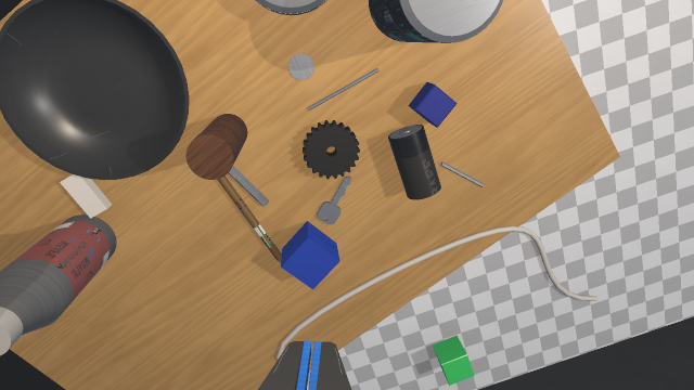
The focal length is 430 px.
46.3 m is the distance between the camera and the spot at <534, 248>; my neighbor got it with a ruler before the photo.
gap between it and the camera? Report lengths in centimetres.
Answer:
It looks closer to 46.3 centimetres, so I'd double-check that 46.3 m.
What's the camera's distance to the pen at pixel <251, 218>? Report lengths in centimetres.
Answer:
40.8 centimetres
